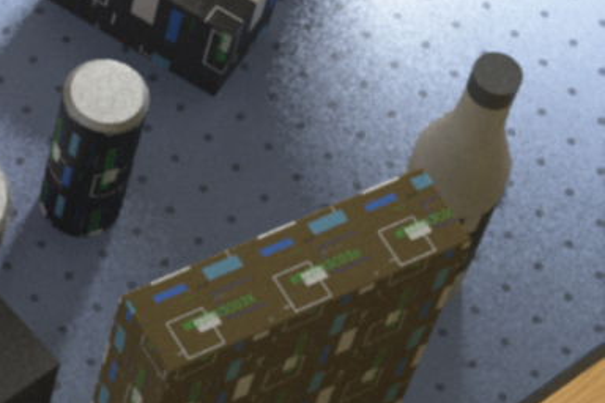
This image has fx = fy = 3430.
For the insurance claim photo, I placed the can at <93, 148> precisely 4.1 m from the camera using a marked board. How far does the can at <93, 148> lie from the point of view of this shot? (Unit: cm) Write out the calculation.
Depth = 410.0 cm (from the question)
There's nothing to calculate: the depth is 410.0 cm.
